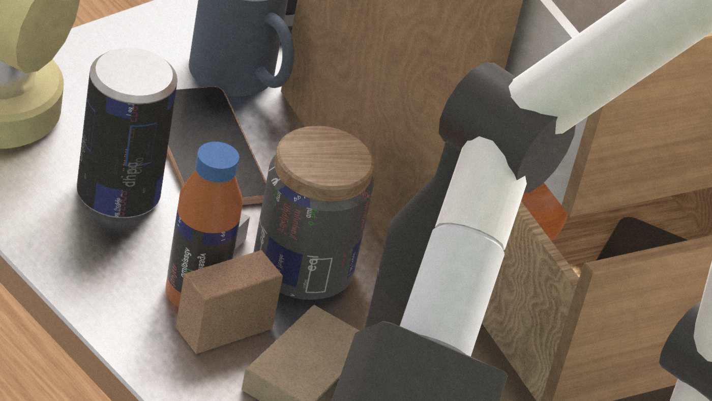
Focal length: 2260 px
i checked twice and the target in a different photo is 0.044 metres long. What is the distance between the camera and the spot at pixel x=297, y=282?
1.7 metres
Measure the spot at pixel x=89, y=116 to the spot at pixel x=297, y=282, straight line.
0.2 metres
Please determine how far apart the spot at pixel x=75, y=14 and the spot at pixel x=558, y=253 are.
0.44 metres
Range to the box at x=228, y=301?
1.63 metres
